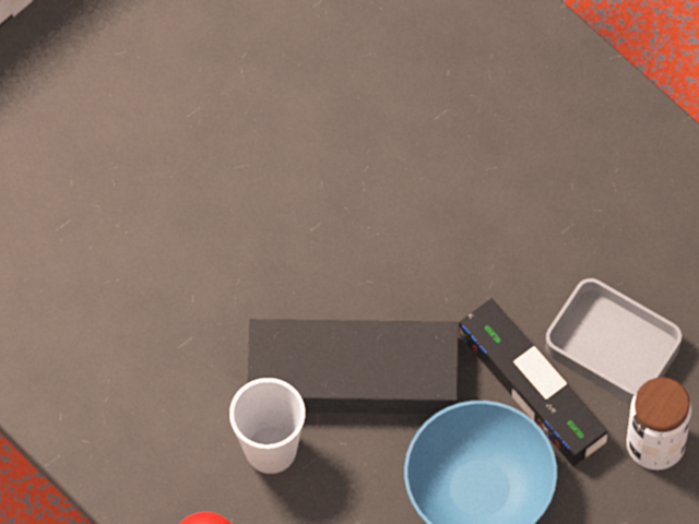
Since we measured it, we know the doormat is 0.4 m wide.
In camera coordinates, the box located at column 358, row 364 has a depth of 4.3 m.
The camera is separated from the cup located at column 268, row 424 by 4.3 m.
